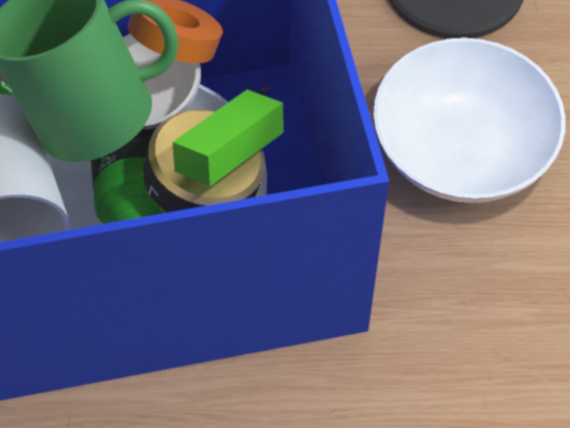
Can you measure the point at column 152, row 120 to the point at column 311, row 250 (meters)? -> 0.18 m.
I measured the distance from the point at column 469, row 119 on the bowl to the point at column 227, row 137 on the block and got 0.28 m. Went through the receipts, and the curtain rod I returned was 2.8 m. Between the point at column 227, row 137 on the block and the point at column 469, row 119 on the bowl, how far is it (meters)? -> 0.28 m.
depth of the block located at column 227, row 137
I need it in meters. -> 1.16 m.
